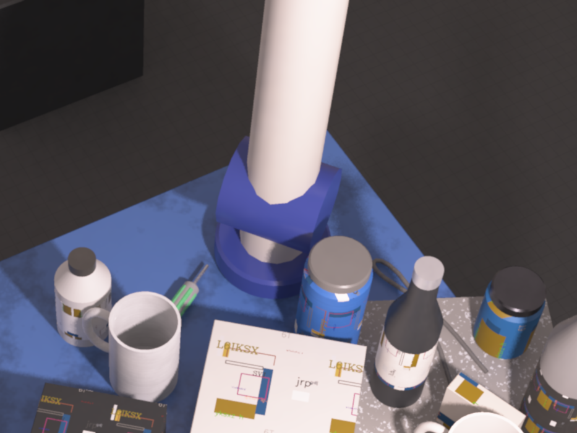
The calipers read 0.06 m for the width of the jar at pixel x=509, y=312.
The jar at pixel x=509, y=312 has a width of 0.06 m.
